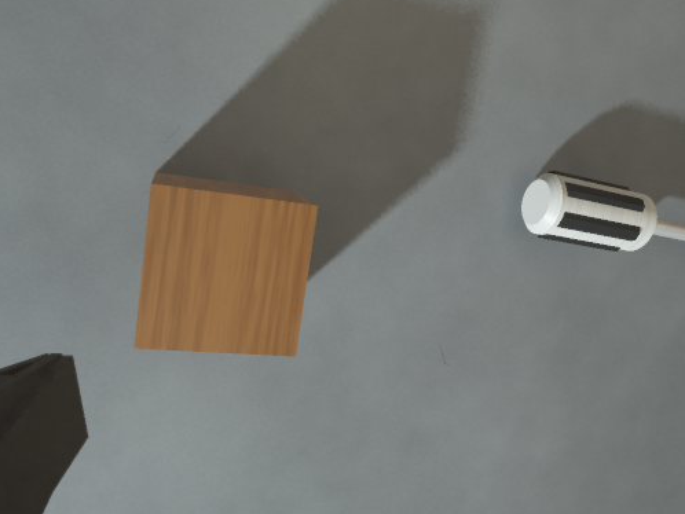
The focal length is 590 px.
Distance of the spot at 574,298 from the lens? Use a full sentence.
In camera coordinates, the spot at 574,298 has a depth of 24.9 centimeters.
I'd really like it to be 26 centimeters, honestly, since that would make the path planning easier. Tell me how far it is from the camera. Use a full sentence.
Along the camera's viewing axis, the spot at 574,298 is 24.9 centimeters out.
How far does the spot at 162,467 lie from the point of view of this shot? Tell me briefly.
The depth at the spot at 162,467 is 21.5 centimeters.
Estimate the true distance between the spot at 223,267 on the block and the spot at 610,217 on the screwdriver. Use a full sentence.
The direct distance between the spot at 223,267 on the block and the spot at 610,217 on the screwdriver works out to 14.4 centimeters.
